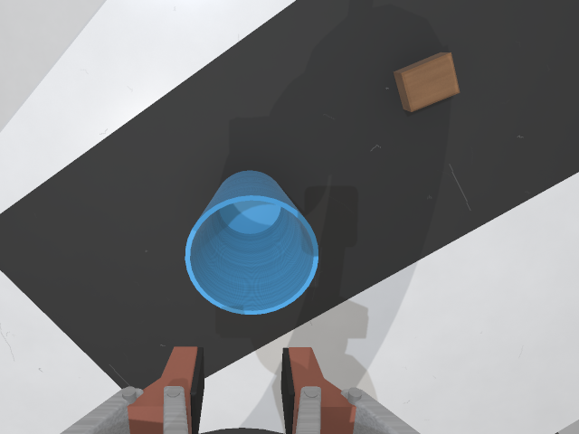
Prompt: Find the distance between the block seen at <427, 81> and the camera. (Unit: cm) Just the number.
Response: 30.4

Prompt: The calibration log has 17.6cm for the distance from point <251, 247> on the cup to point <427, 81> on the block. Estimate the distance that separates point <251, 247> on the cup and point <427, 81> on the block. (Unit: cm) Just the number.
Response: 17.6

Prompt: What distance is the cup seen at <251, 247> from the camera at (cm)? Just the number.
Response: 33.3

